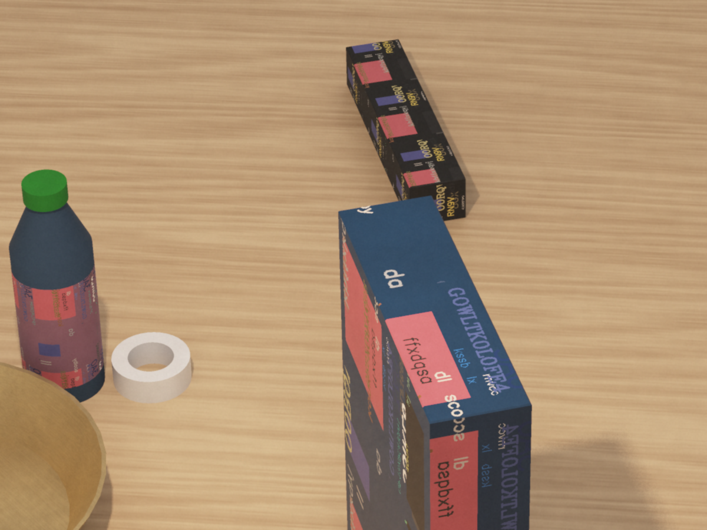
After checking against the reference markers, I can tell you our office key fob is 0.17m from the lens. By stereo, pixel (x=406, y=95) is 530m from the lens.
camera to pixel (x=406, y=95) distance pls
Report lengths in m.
That 530m doesn't fit this picture. I'd estimate 2.2m.
